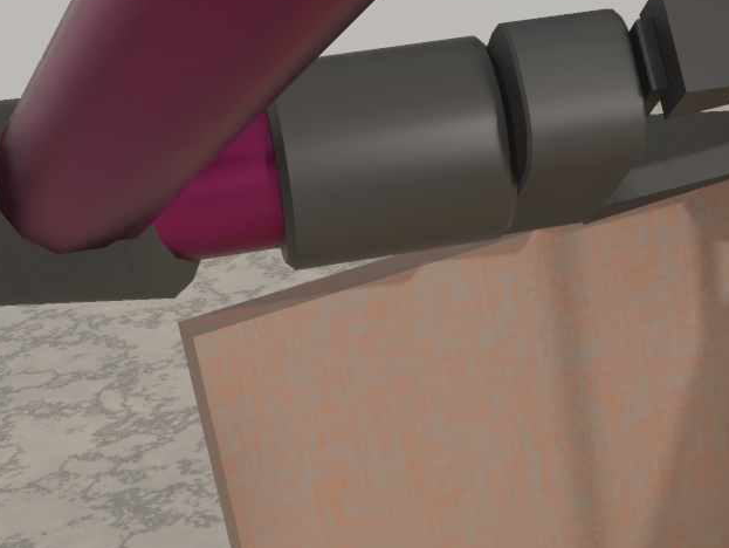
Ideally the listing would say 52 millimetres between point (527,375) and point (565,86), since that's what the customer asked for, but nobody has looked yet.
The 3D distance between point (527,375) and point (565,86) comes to 165 millimetres.
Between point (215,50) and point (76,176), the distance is 95 millimetres.
